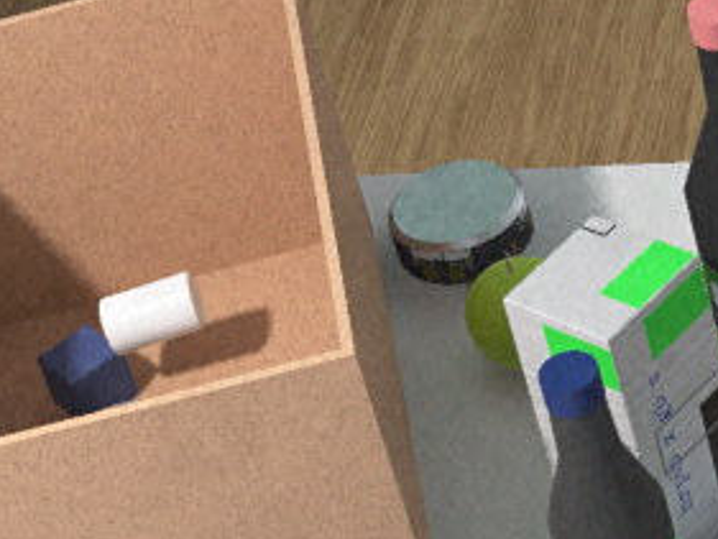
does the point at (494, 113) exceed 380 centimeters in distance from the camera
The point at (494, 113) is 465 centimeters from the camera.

yes

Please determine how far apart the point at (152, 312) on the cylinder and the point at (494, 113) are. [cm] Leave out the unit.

201

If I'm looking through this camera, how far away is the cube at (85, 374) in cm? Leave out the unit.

271

